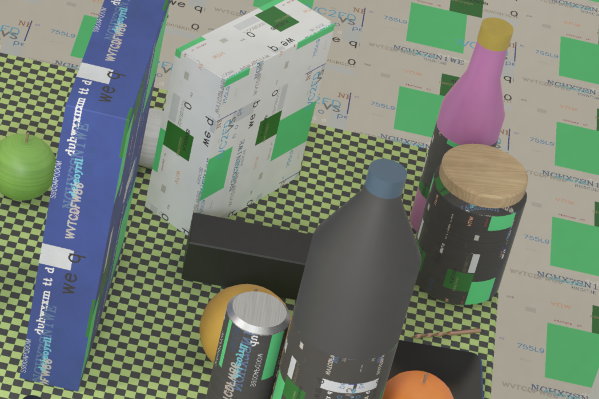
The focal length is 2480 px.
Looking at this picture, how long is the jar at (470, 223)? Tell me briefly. Around 0.15 metres long.
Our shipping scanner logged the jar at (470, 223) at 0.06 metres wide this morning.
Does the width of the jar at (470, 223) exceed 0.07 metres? No.
